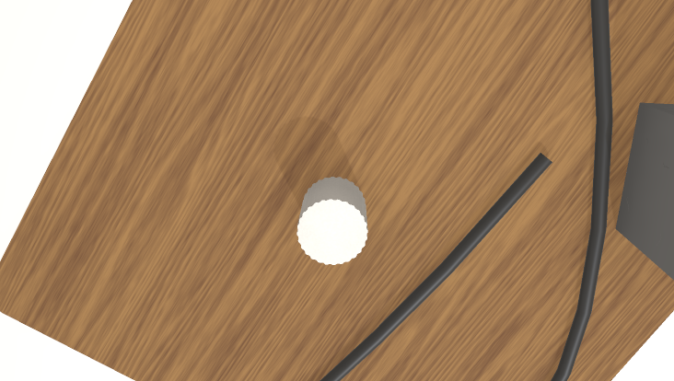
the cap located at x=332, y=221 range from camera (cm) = 23
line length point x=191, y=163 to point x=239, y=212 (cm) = 3
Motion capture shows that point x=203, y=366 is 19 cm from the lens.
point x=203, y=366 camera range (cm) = 19
